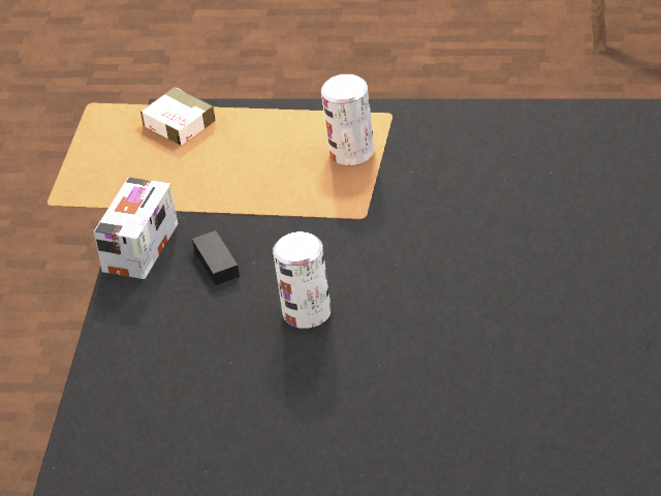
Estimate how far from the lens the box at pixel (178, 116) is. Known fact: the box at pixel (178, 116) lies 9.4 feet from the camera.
9.4 feet
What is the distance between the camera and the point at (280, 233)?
about 9 feet
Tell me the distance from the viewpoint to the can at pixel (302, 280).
about 8.4 feet
